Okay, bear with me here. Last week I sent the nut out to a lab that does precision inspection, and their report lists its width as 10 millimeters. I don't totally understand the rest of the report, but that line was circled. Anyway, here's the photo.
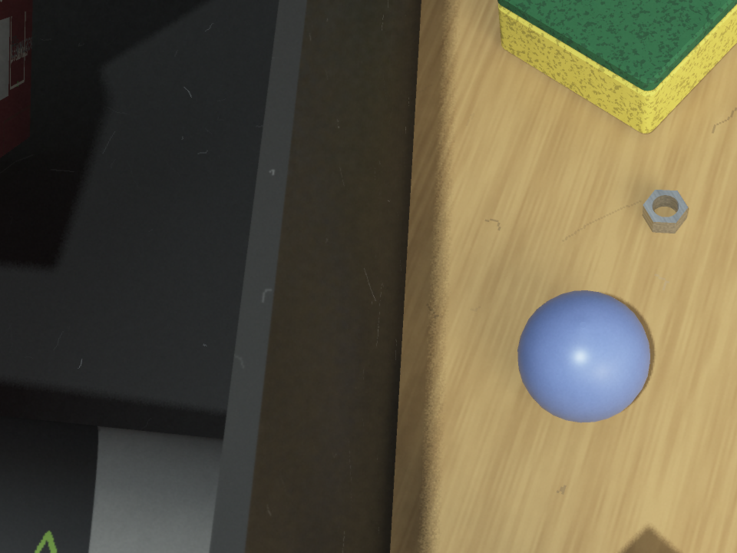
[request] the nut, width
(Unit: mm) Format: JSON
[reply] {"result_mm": 10}
